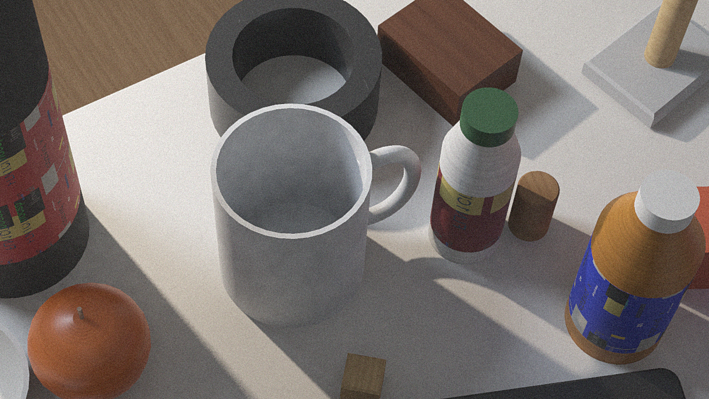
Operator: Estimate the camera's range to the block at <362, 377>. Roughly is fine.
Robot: 72 cm.
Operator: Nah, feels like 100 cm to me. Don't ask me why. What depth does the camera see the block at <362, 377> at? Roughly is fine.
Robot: 72 cm.
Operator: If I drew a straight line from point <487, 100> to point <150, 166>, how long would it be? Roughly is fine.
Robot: 23 cm.
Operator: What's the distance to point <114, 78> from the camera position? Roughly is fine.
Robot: 203 cm.
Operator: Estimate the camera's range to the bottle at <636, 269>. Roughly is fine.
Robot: 68 cm.
